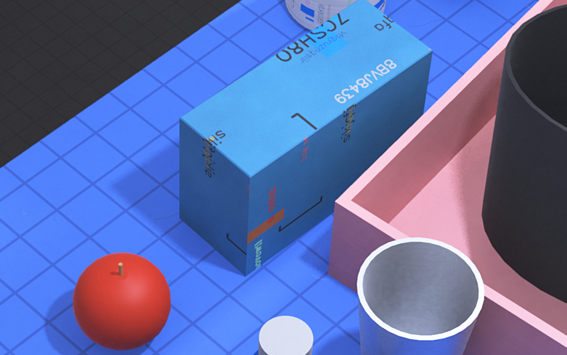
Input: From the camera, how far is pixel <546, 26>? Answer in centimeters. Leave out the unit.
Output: 120.9
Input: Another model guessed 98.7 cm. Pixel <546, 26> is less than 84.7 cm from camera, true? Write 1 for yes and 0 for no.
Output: 0
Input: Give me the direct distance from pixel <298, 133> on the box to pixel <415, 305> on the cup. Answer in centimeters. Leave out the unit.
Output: 12.9
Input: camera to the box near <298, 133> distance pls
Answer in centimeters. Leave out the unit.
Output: 117.1
